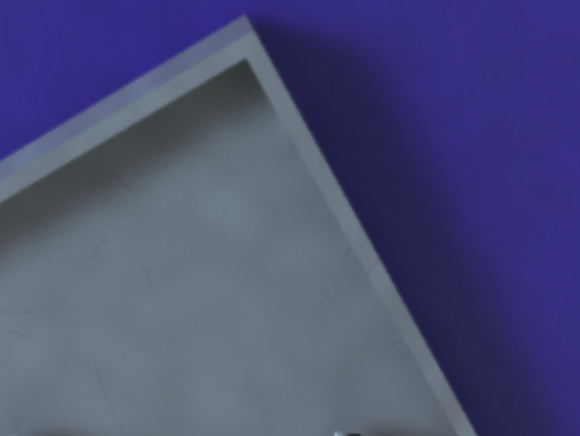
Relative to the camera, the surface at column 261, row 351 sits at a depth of 0.13 meters.
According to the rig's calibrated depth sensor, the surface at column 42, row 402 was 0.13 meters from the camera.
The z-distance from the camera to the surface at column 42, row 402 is 0.13 meters.
